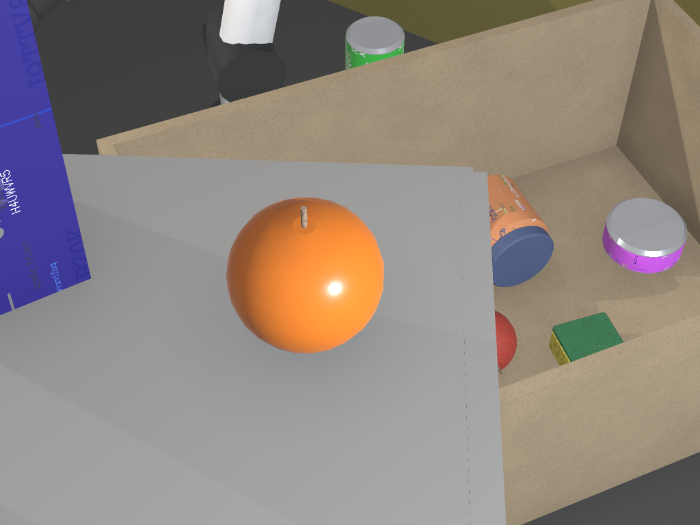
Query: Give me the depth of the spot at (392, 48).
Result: 135.5 cm
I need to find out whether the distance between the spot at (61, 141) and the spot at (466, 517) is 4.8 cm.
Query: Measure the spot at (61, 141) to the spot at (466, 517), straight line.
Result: 105.7 cm
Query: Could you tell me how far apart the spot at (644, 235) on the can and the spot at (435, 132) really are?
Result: 24.5 cm
